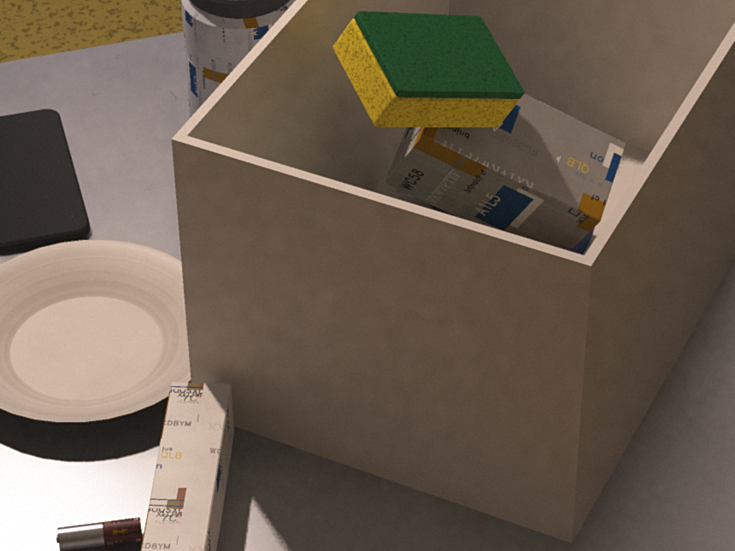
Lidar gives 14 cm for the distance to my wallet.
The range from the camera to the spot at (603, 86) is 168 cm.
